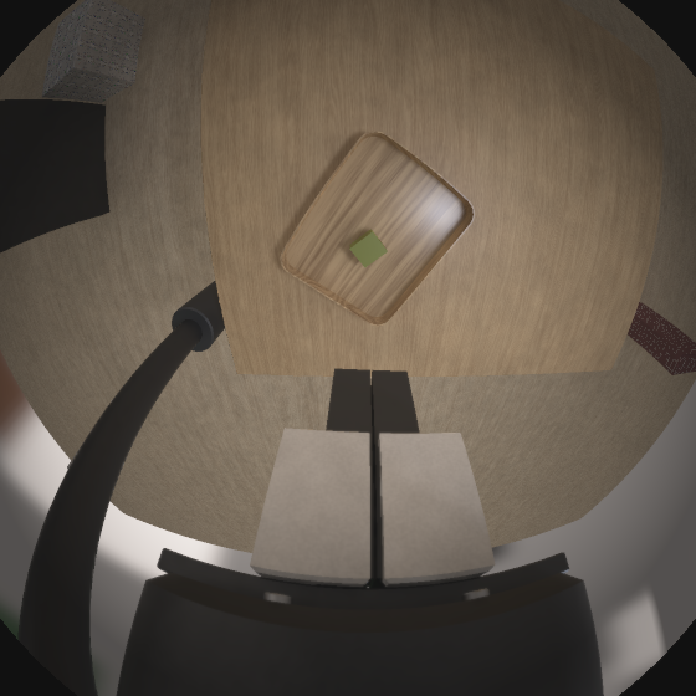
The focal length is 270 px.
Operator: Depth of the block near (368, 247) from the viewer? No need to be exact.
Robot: 13 inches
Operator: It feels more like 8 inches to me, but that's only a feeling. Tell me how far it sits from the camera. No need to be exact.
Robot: 13 inches
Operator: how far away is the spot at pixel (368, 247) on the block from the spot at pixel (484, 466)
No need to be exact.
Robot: 82 inches
